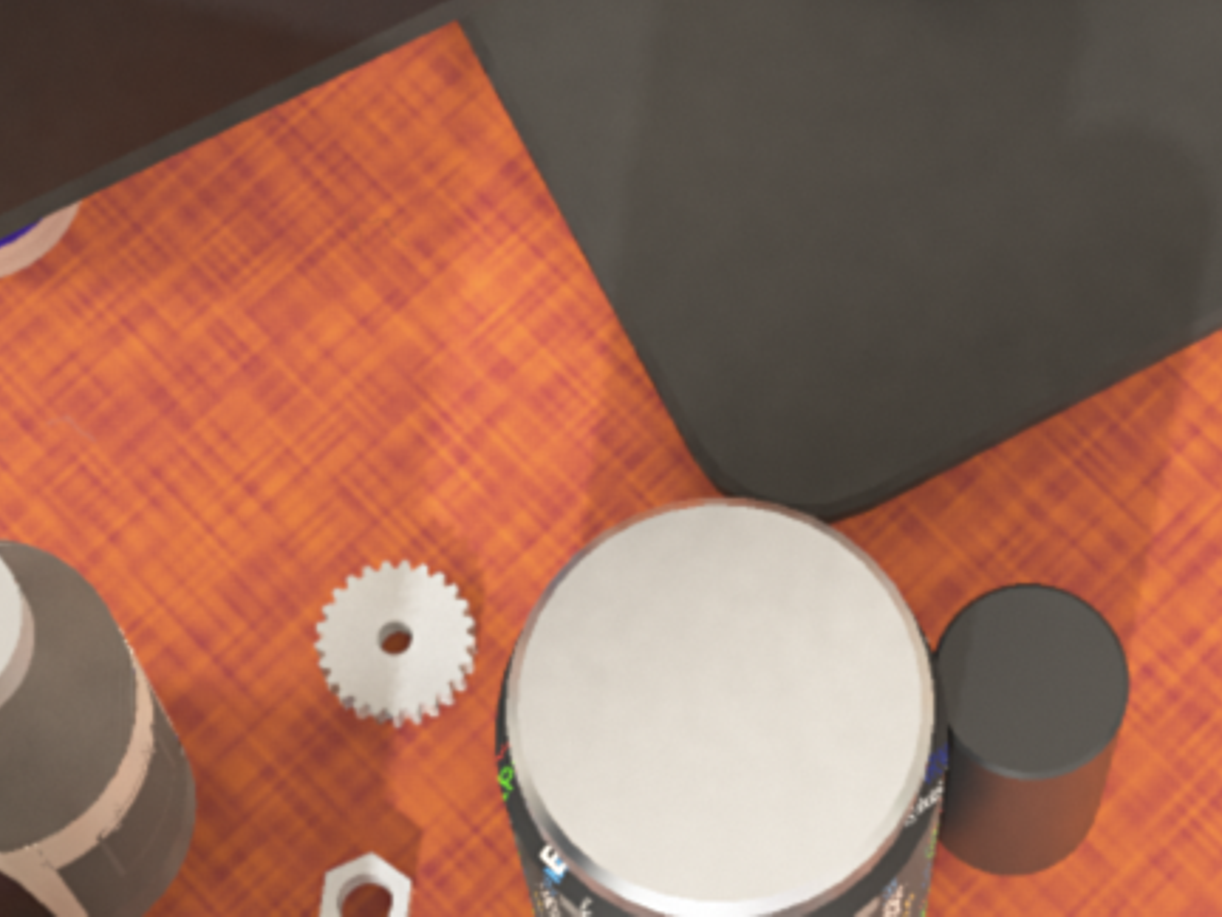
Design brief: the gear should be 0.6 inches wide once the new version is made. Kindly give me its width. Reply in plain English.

It's about 1.2 inches across.

